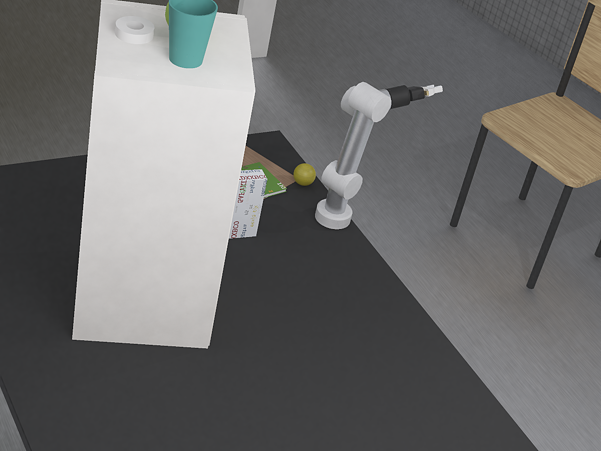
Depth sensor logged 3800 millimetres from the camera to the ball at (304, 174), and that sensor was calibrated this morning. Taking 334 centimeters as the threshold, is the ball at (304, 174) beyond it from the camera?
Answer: Yes.
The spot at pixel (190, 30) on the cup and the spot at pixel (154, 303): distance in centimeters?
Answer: About 77 centimeters.
